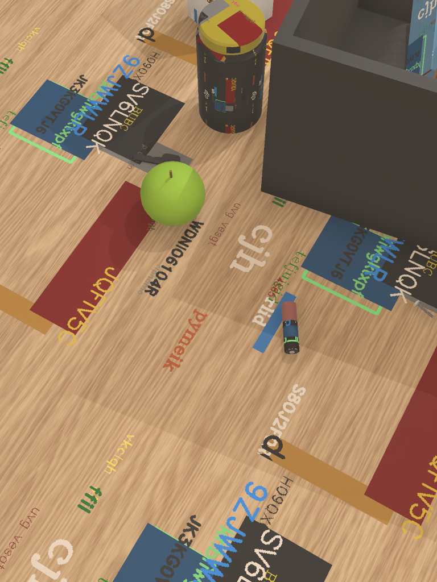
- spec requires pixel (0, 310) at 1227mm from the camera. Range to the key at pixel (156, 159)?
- 863mm or so.
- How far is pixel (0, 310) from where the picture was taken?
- 789mm or so.
